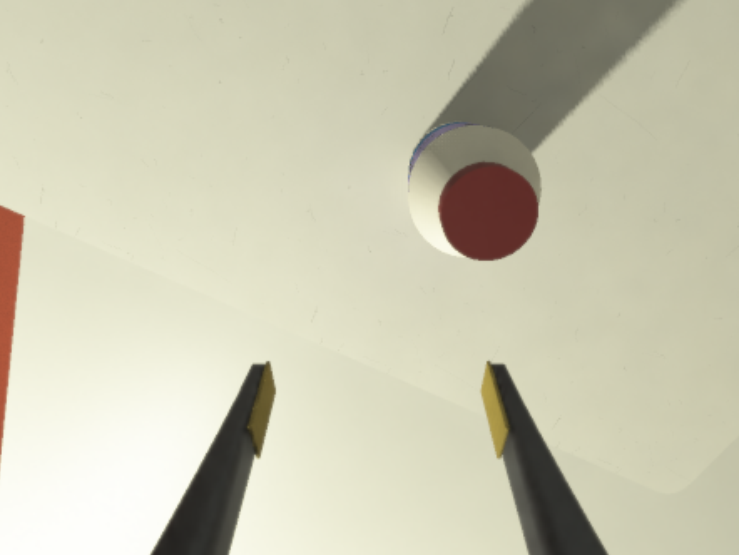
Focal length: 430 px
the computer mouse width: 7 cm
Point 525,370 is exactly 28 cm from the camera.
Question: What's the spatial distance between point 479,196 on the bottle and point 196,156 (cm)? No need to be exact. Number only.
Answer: 18

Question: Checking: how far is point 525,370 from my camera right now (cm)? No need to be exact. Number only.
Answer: 28

